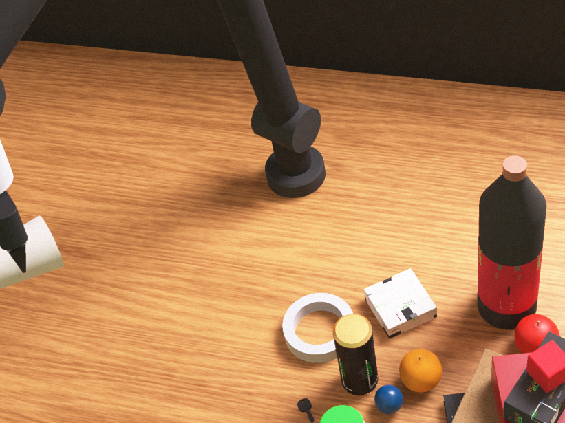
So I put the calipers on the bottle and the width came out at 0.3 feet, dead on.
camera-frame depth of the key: 4.7 feet
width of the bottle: 0.3 feet
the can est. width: 0.2 feet
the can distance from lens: 4.5 feet
